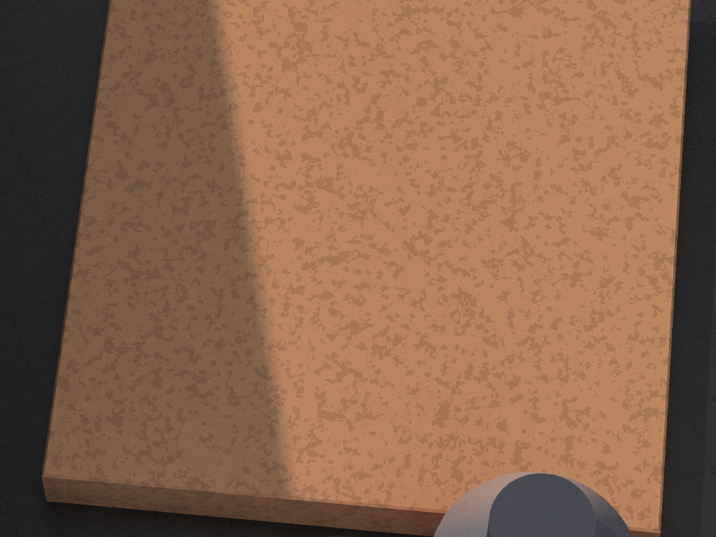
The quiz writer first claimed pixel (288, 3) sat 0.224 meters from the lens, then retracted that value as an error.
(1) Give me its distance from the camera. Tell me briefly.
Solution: Close to 1.11 meters.
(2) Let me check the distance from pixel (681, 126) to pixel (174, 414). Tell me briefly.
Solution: Approximately 0.195 meters.
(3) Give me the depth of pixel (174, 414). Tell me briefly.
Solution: Roughly 1.046 meters from the viewpoint.
